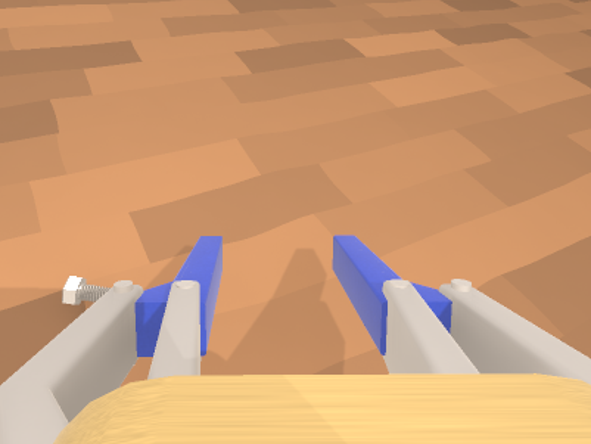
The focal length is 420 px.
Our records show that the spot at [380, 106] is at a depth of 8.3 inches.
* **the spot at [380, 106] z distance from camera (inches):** 8.3
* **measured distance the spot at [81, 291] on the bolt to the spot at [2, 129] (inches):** 3.3
